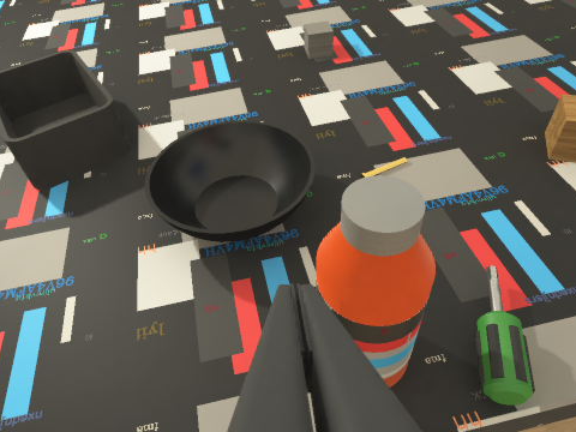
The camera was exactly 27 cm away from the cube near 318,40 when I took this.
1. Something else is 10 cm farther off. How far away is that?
37 cm
